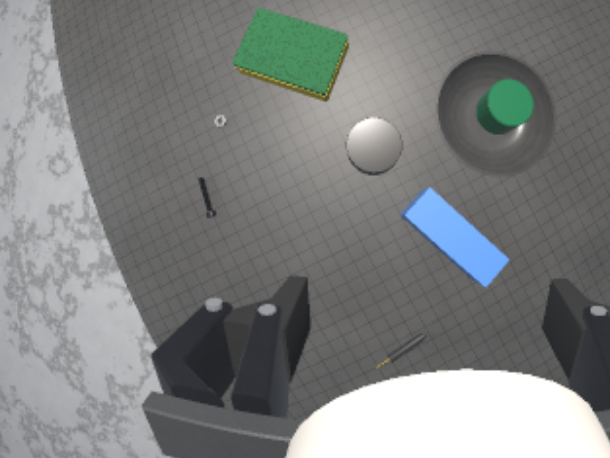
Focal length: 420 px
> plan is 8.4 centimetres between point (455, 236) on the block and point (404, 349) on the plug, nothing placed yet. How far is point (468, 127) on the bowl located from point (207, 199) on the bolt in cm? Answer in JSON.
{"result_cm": 24.4}
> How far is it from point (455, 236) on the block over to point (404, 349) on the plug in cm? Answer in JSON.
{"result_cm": 11.5}
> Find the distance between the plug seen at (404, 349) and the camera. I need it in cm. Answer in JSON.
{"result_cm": 35.9}
